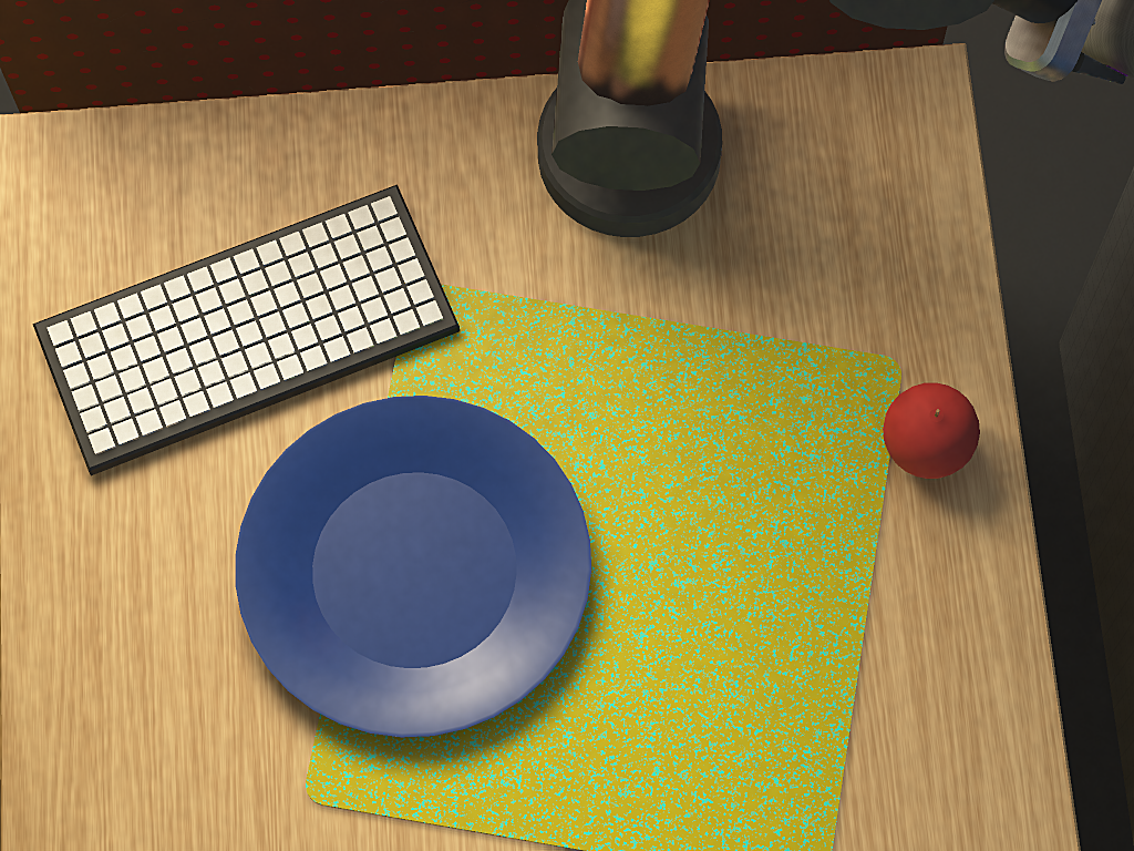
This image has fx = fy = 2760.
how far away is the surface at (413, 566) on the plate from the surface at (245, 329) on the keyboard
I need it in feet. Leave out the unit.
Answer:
0.7
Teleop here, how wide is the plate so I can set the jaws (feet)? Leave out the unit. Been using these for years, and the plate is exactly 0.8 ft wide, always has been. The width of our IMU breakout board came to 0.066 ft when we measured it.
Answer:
0.8
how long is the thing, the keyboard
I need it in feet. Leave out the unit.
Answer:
0.9
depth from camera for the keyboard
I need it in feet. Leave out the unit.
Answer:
6.4
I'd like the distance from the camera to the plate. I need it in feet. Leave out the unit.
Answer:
6.3
